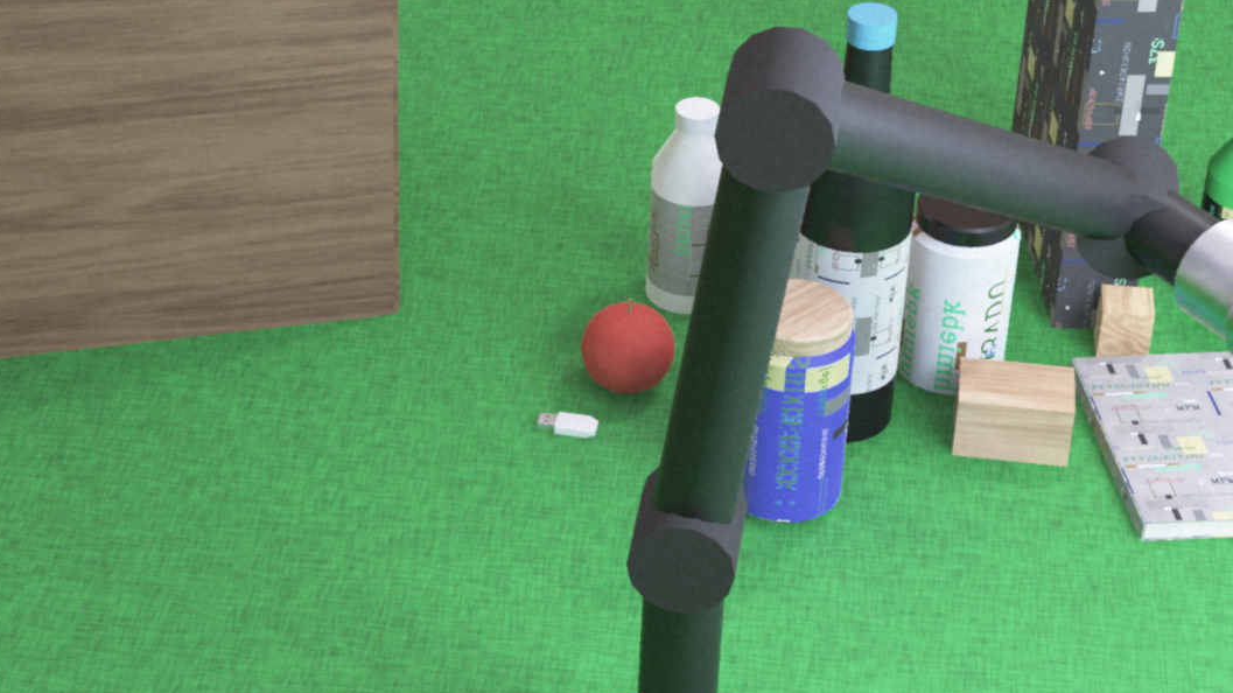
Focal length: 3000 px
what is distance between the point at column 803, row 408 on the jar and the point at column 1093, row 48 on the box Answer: Approx. 0.33 meters.
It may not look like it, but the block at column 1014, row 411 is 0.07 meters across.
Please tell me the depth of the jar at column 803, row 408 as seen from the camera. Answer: Approx. 1.69 meters.
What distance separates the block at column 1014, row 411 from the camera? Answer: Approx. 1.78 meters.
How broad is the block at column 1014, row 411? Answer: 0.07 meters.
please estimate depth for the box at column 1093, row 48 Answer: Approx. 1.8 meters.
